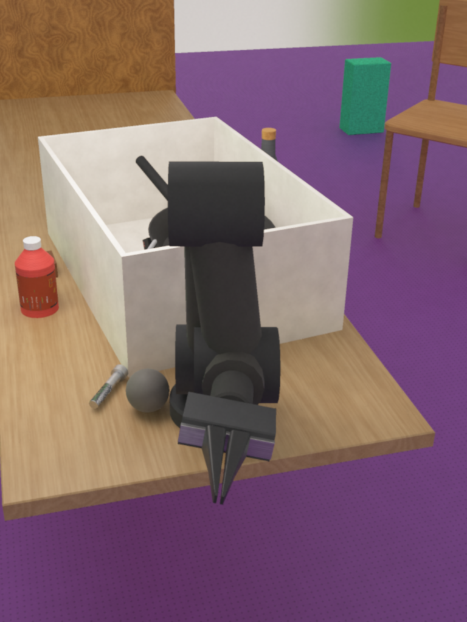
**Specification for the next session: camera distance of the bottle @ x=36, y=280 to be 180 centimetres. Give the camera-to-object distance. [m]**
1.46

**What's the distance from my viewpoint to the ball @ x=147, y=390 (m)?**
1.22

